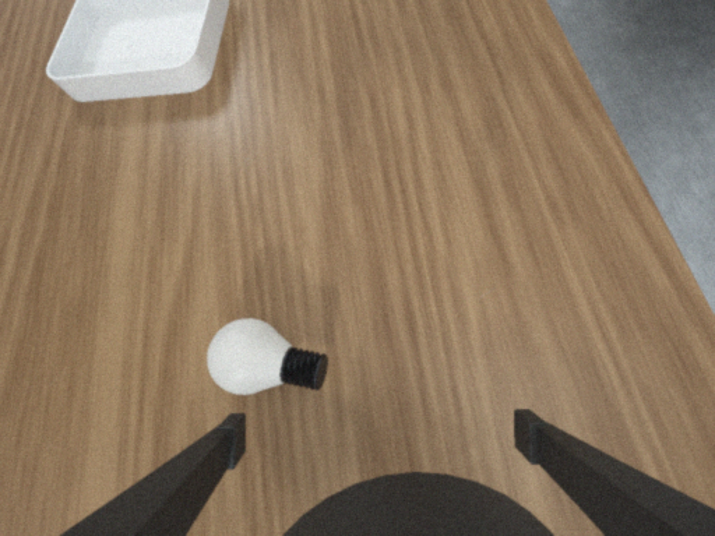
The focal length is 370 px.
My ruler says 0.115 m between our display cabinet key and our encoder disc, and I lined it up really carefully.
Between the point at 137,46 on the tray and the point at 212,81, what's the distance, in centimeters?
12.7 cm
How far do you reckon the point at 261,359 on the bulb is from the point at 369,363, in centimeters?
8.1 cm
